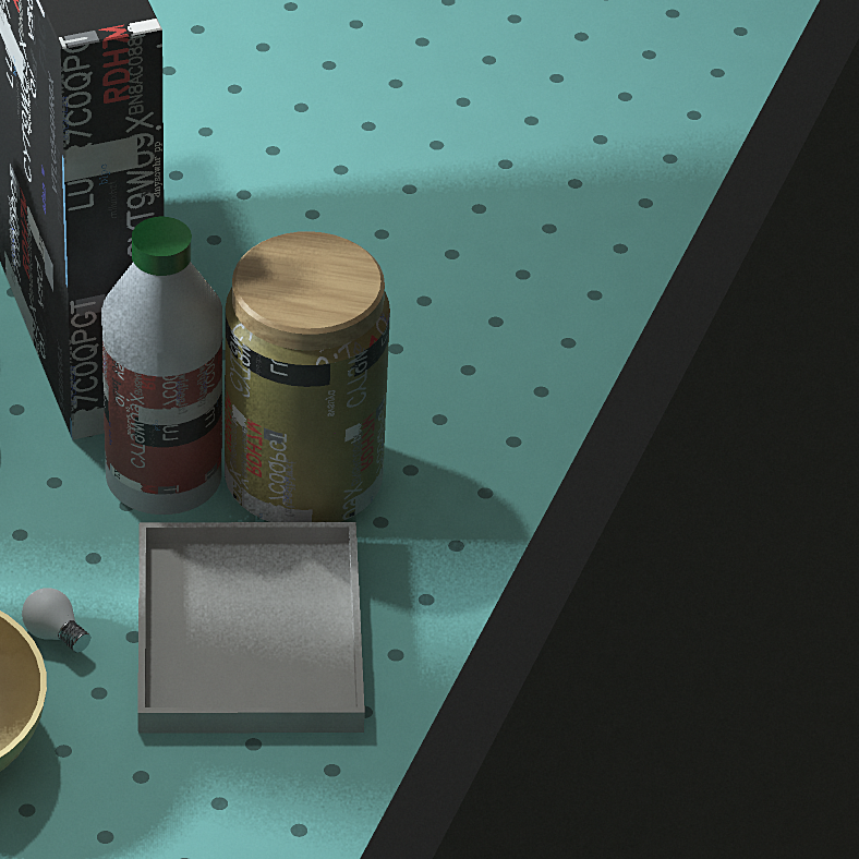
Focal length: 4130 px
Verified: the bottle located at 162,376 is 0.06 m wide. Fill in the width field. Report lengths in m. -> According to the information above, 0.06 m.
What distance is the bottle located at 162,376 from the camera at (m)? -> Depth: 2.07 m.
